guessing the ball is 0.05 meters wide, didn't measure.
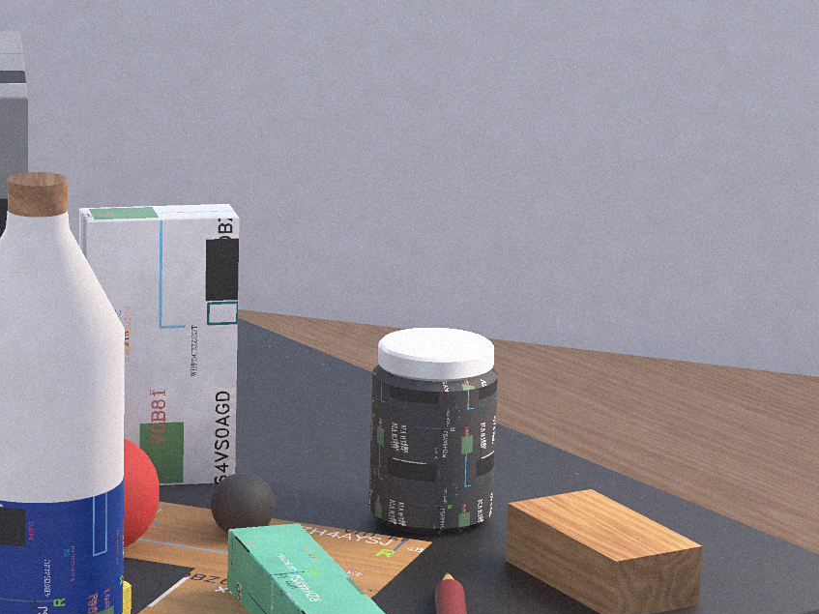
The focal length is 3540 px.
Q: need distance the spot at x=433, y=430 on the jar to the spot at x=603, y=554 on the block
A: Around 0.16 meters.
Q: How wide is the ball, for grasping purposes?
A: Around 0.04 meters.
